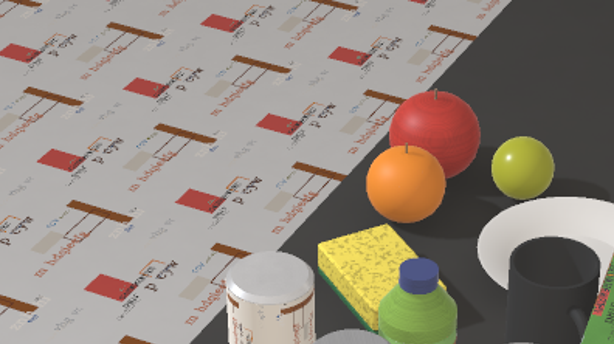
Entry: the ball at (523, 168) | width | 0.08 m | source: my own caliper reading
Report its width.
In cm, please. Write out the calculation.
Physical span ≈ 8.0 cm (your figure)
Answer: 8.0 cm
